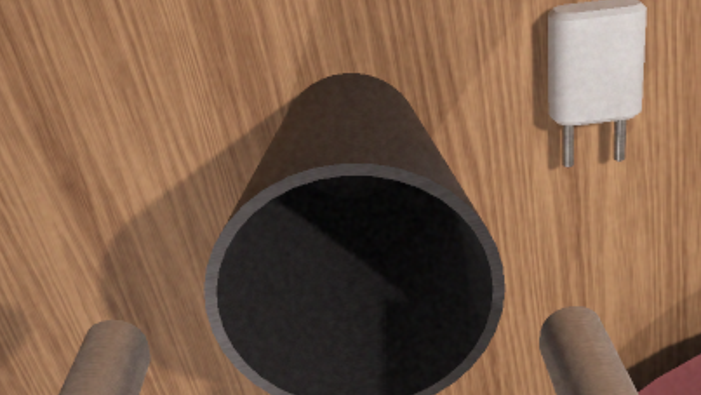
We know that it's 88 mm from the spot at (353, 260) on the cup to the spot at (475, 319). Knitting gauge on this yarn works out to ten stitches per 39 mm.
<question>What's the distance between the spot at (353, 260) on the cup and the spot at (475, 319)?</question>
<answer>88 mm</answer>
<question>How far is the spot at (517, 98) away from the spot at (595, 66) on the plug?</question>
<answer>about 43 mm</answer>
